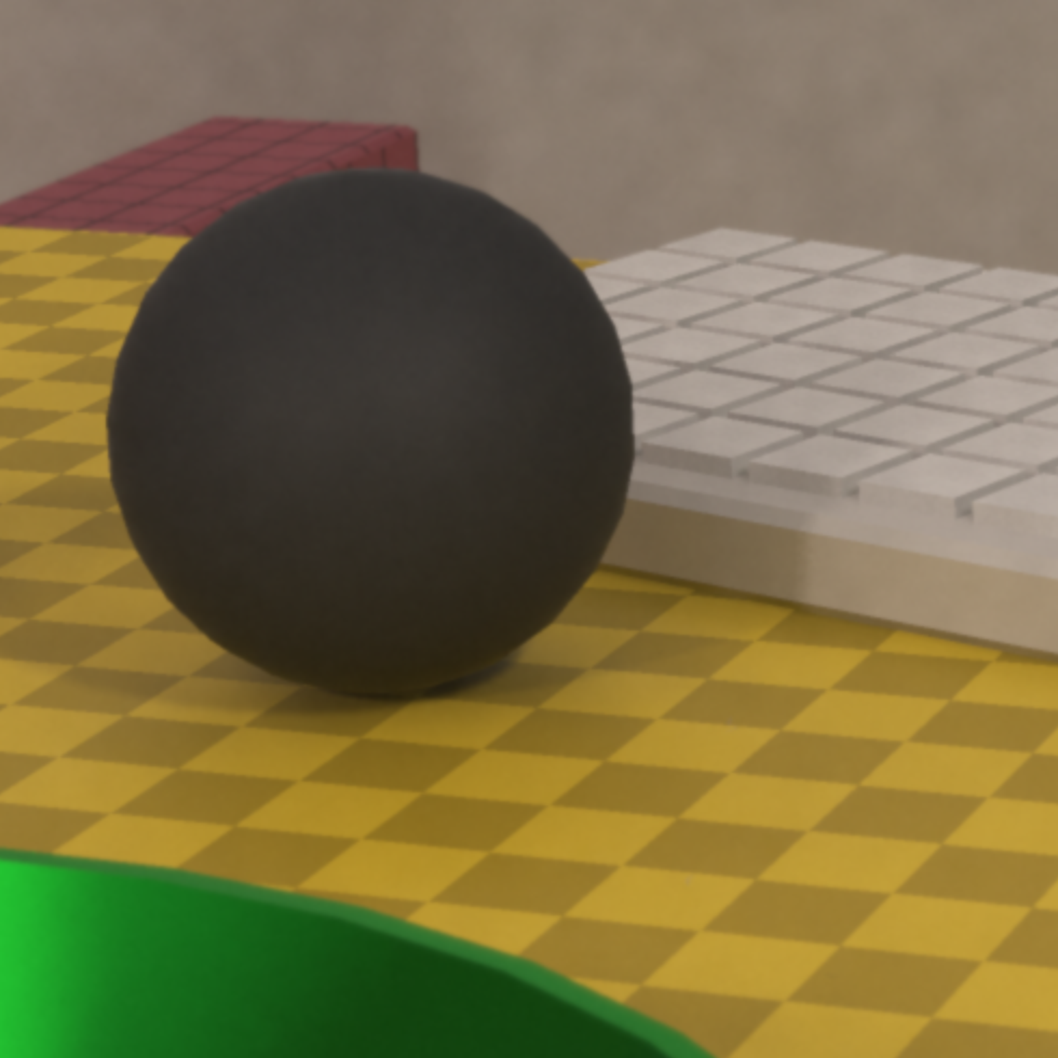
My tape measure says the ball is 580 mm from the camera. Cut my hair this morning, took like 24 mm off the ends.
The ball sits 580 mm from the camera.
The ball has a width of 67 mm.
